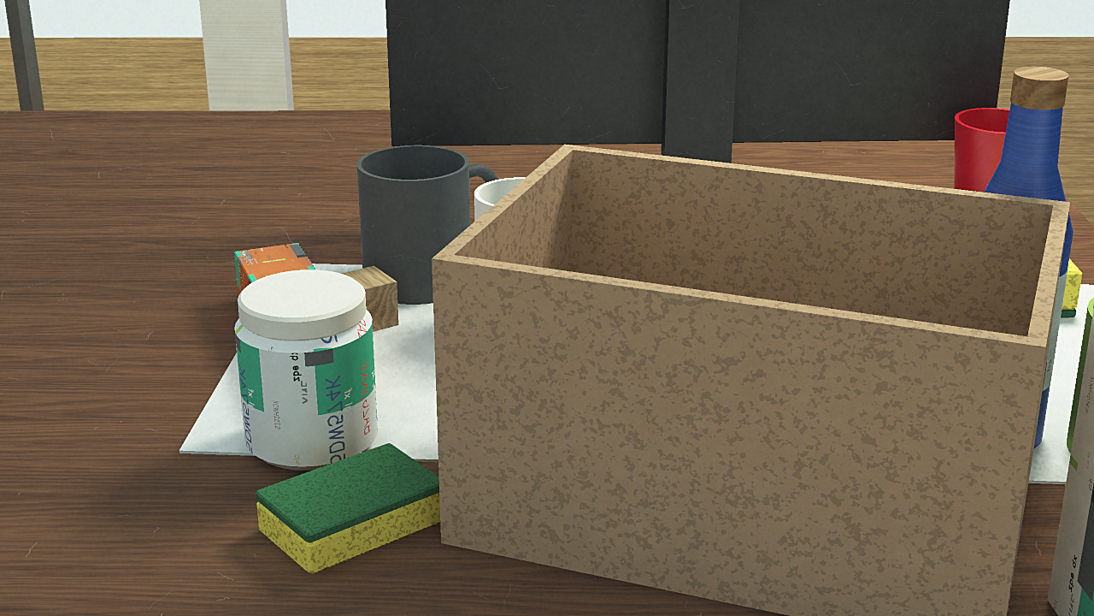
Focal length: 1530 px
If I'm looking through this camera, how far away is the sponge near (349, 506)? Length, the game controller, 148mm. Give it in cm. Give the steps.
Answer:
Physical size ~ 9.9 cm
Endpoints: (268, 537), (437, 476)
Size in the image = sqrt((437 - 268)**2 + (537 - 476)**2) = 180 px
Distance from the camera = focal length * physical size / size in the image = 1530 * 9.9 / 180 = 84.2 cm
